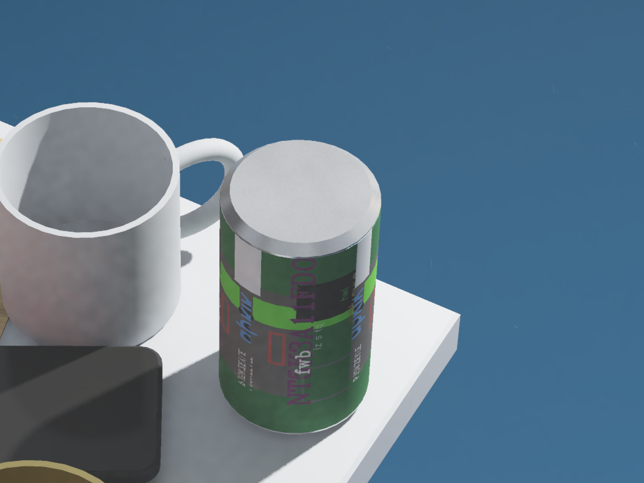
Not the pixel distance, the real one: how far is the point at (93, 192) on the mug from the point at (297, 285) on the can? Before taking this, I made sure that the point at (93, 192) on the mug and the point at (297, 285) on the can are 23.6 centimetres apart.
23.6 centimetres

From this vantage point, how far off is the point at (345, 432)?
about 159 centimetres

